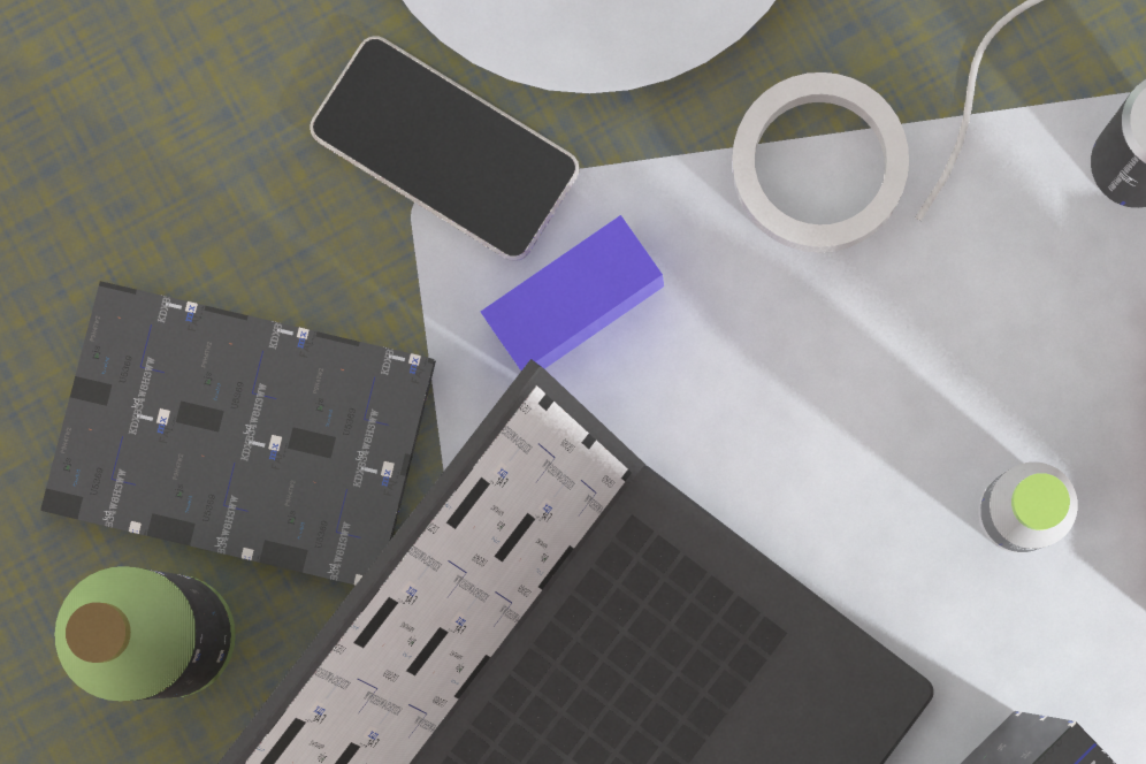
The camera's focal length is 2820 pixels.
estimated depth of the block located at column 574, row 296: 1.58m
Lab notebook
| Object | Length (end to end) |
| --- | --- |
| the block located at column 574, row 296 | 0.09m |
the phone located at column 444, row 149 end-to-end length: 0.14m
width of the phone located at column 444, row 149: 0.07m
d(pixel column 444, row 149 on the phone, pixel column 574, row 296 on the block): 0.12m
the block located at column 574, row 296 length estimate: 0.09m
